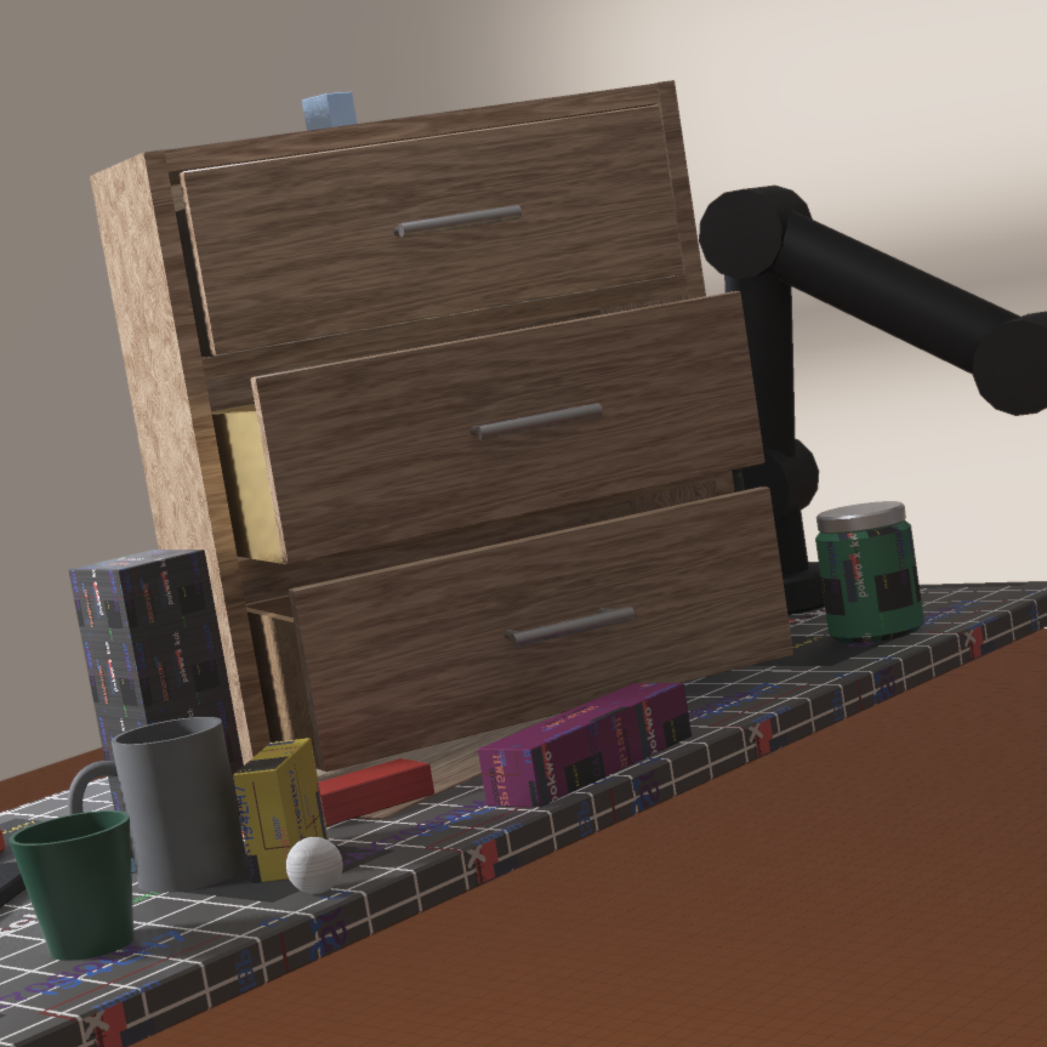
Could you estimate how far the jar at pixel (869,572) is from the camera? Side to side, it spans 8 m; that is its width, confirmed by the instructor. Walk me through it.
8 m can't be right, so I'll go by the picture.
Real size: about 8.1 cm
Edges: (821, 578), (916, 566)
Size in pixels = sqrt((916 - 821)^2 + (578 - 566)^2) = 96 px
Focal length: about 2230 px
Distance from the camera = focal length * real size / size in pixels = 2230 * 8.1 / 96 = 188.2 cm
